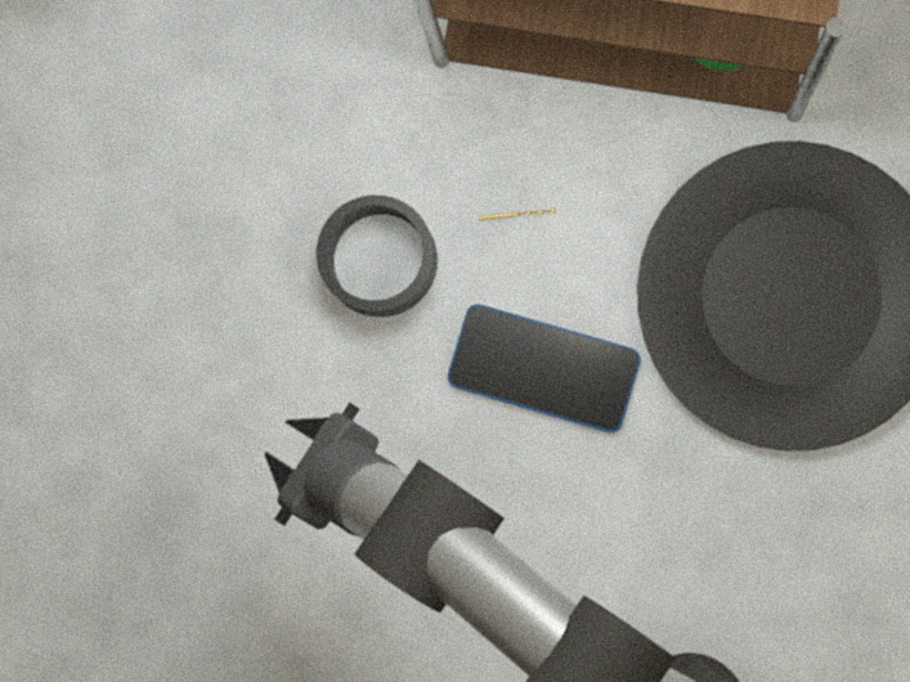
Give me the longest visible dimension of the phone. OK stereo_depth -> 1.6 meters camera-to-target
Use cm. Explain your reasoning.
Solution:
Distance = 160.0 cm (as stated)
Endpoints: (457, 343), (631, 393)
Apparent size = √((631 - 457)² + (393 - 343)²) = 181 px
Focal length ≈ 2040 px
Actual size = distance · apparent size / focal length = 160.0 · 181 / 2040 = 14.2 cm
